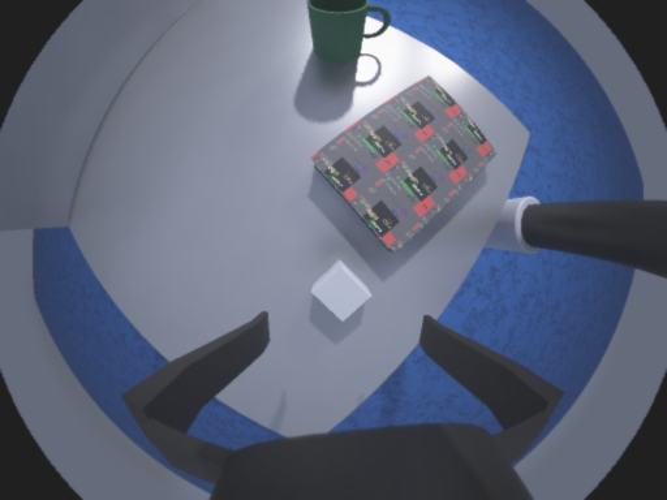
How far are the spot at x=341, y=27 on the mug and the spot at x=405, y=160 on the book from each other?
19.1 cm

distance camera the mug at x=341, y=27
16.9 cm

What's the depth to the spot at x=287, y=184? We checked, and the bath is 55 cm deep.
26.1 cm

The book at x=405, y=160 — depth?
22.6 cm

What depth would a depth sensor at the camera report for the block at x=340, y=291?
23.3 cm

